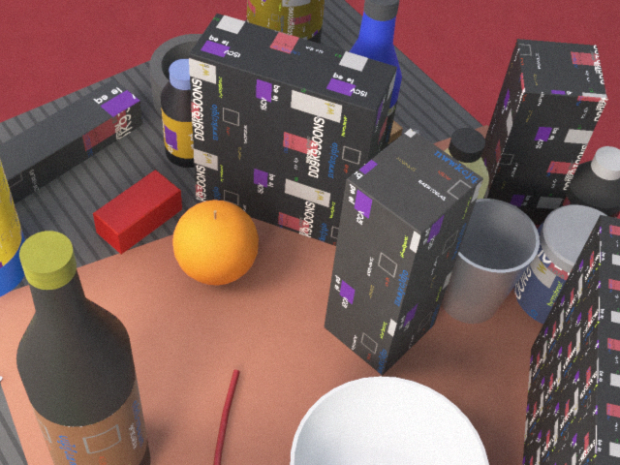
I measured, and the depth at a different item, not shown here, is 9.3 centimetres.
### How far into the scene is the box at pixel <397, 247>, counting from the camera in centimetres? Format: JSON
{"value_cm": 68.9}

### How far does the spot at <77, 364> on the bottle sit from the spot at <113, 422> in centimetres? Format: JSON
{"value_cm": 7.7}

